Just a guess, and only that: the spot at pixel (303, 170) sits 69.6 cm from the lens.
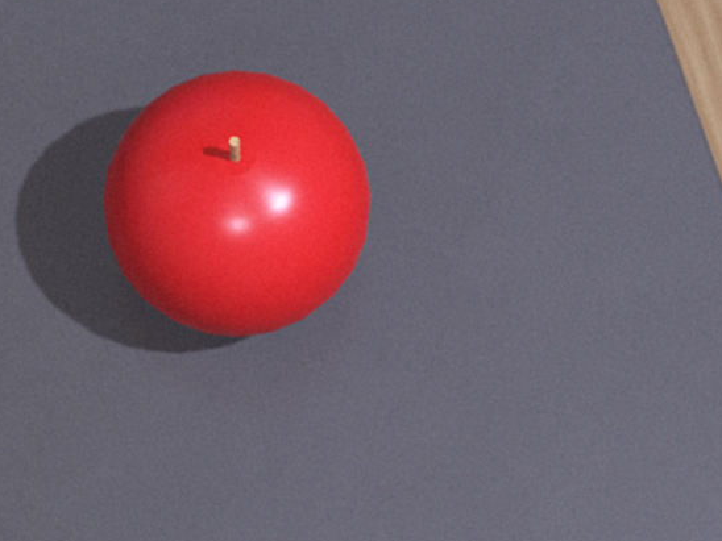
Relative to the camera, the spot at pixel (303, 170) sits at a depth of 55.2 cm.
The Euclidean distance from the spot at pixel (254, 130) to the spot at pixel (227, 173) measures 1.3 cm.
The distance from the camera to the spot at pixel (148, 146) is 55.6 cm.
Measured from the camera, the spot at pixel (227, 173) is 54.7 cm away.
